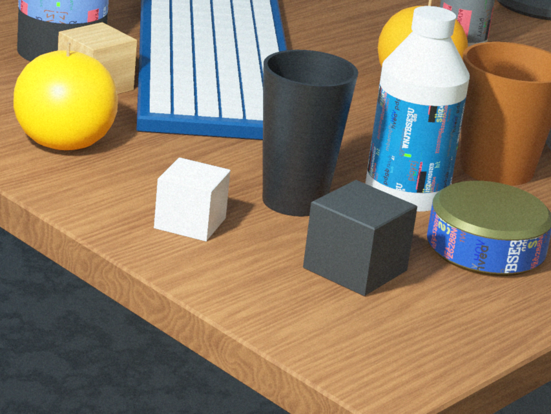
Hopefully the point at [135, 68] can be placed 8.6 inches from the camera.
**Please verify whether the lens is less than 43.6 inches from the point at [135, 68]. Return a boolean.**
False

